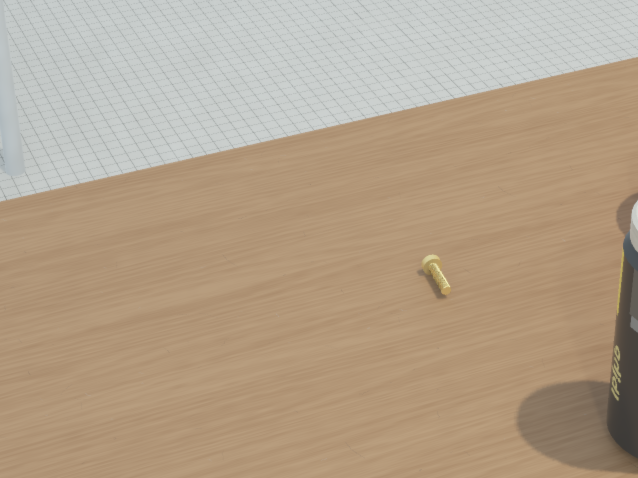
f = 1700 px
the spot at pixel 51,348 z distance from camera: 93.5 centimetres
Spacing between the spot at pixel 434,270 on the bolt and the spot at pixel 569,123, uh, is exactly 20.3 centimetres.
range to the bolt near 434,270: 96.6 centimetres
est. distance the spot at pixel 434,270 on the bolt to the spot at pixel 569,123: 20.3 centimetres
